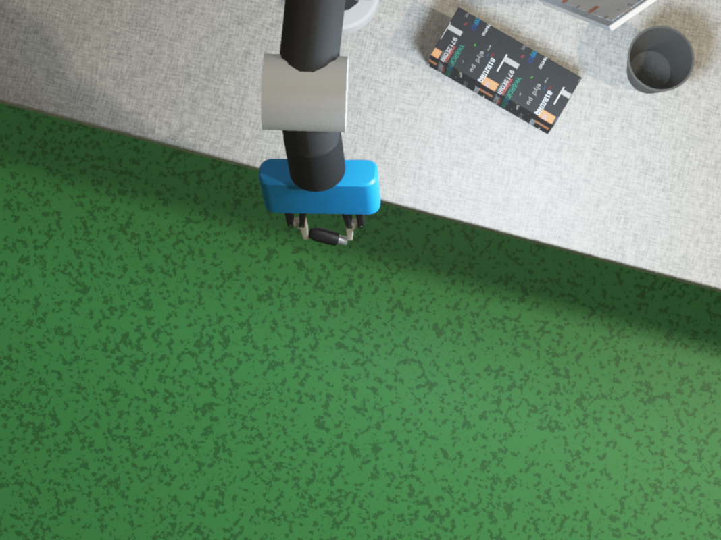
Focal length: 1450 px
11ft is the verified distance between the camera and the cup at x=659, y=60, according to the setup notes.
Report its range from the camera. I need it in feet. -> 11ft.
